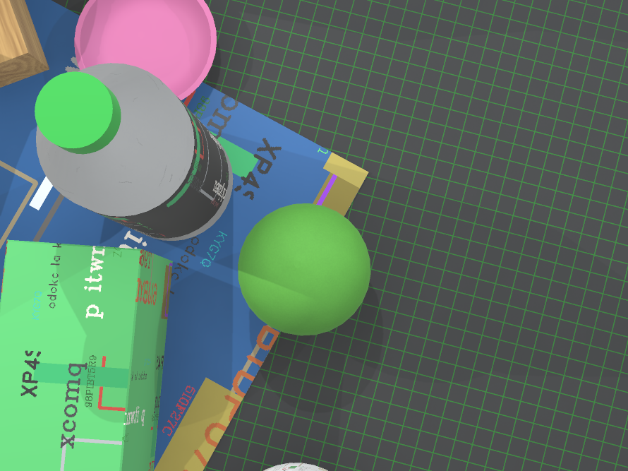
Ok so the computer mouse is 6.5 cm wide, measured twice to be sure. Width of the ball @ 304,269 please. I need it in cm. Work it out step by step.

Distance from the camera ≈ 59.5 cm
Endpoints: (238, 269), (370, 269)
Span in pixels = 370 - 238 = 132 px
Focal length ≈ 1210 px
True span = distance from the camera * span in pixels / focal length = 59.5 * 132 / 1210 = 6.5 cm
